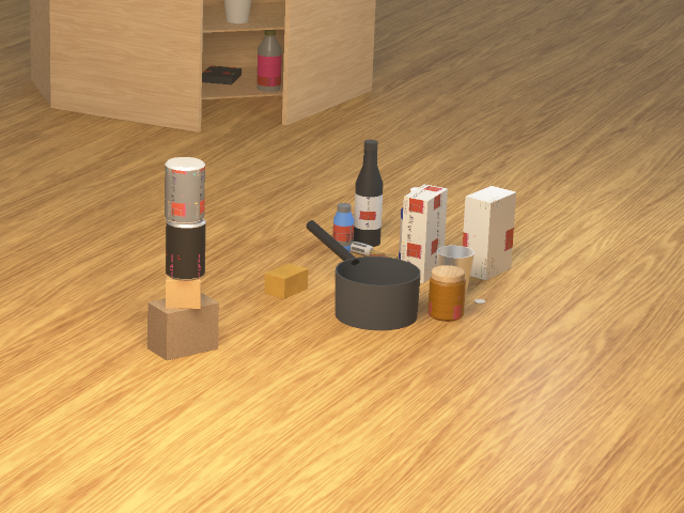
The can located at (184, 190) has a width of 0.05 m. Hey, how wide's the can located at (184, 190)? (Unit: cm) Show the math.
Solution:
True size = 5.0 cm (as stated)
Answer: 5.0 cm
